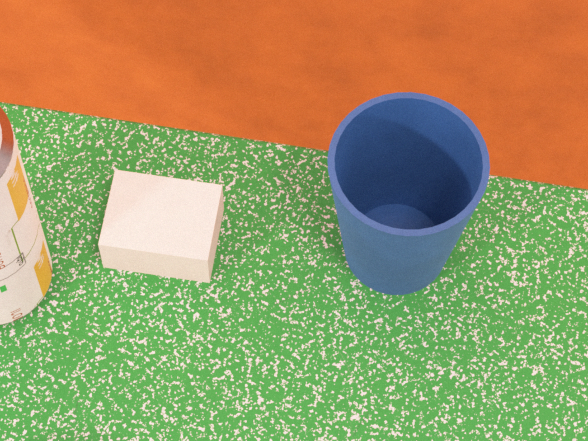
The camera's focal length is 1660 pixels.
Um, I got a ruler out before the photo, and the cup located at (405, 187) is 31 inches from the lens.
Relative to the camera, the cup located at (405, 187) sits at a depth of 31 inches.
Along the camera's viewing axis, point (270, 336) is 30.5 inches out.
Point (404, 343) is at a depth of 30.4 inches.
